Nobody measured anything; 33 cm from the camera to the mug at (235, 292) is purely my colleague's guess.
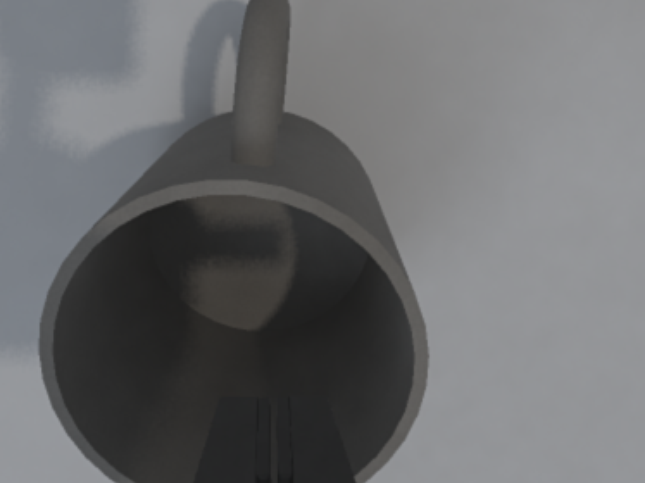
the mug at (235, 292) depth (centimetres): 23
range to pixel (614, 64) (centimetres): 21
